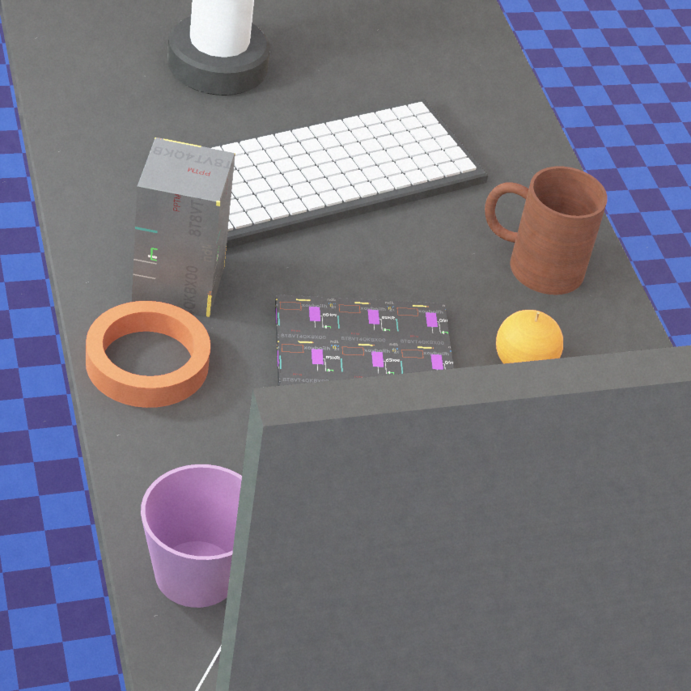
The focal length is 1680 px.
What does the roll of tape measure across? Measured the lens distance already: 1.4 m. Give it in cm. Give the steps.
Distance = 140.0 cm (from the question)
Edge pixels: (86, 354), (209, 354)
Apparent span = 209 - 86 = 123 px
Actual span = distance · apparent span / focal length = 140.0 · 123 / 1680 = 10.2 cm
